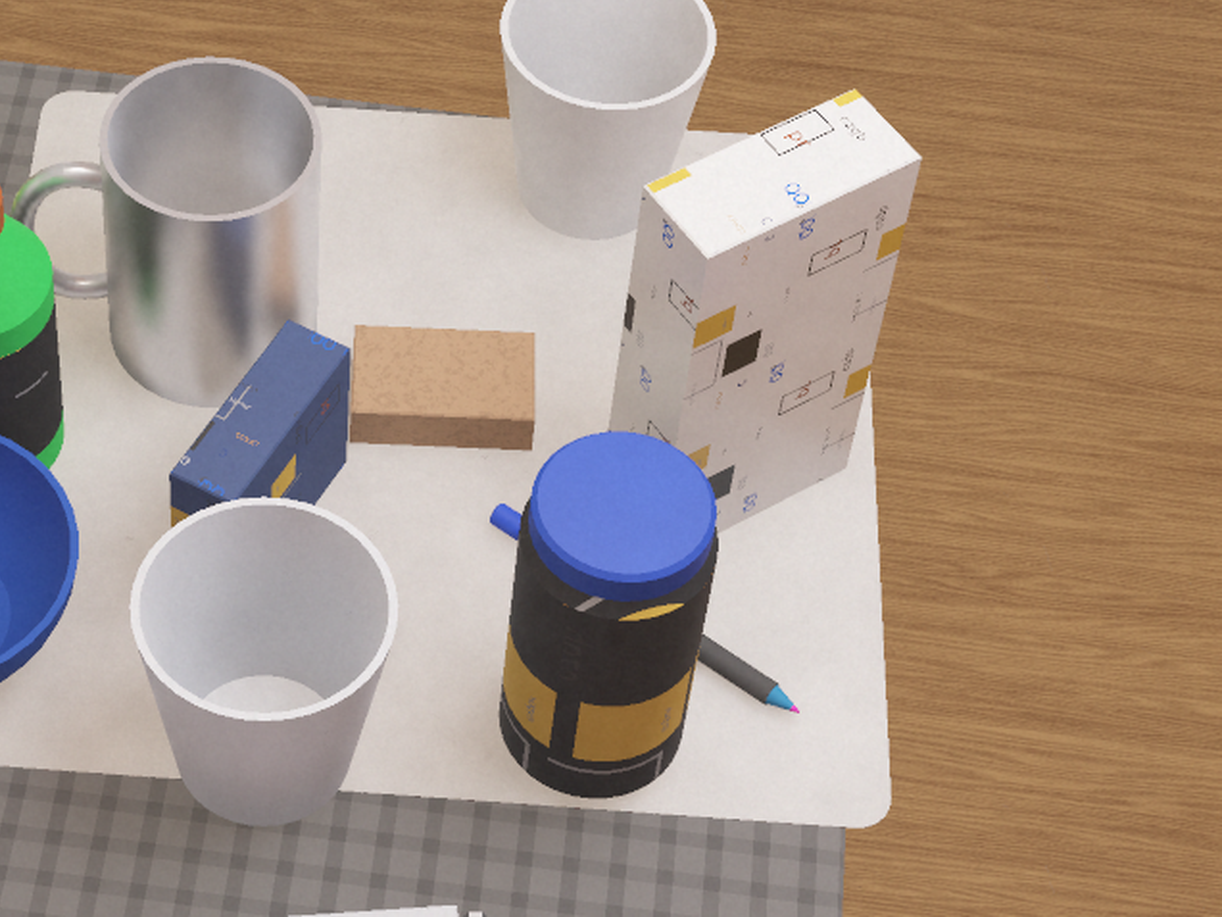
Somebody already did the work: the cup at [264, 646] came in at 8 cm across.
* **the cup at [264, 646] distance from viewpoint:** 104.6 cm.
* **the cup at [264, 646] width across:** 8 cm.
